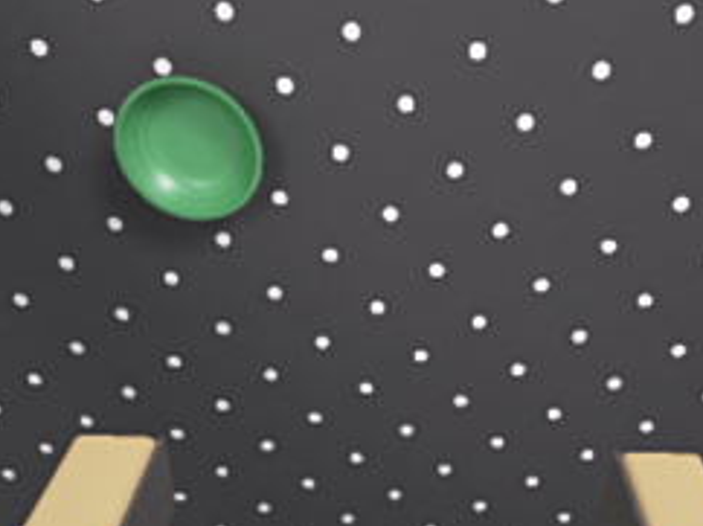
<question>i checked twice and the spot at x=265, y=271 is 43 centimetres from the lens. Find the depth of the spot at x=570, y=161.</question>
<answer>38 centimetres</answer>
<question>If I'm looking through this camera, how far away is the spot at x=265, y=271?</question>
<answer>43 centimetres</answer>
